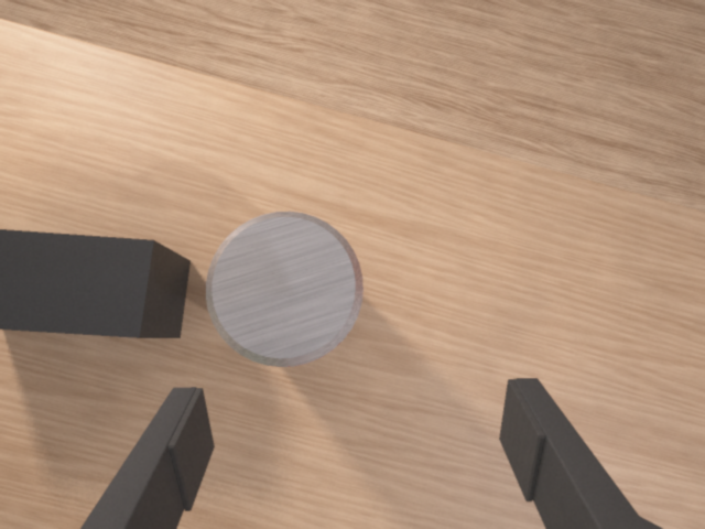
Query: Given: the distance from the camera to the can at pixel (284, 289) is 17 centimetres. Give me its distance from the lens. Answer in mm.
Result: 170 mm.
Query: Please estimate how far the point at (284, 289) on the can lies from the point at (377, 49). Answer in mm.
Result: 961 mm.
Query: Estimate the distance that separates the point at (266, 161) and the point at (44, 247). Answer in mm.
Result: 133 mm.
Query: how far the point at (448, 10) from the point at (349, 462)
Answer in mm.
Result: 1074 mm.
